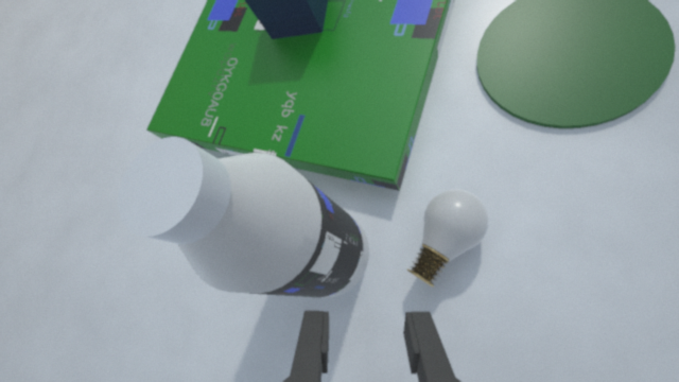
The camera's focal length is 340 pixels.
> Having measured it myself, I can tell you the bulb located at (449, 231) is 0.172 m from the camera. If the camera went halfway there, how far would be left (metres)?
0.086 m.
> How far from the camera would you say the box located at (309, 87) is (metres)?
0.241 m.
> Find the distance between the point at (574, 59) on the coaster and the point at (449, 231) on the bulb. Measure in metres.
0.134 m.
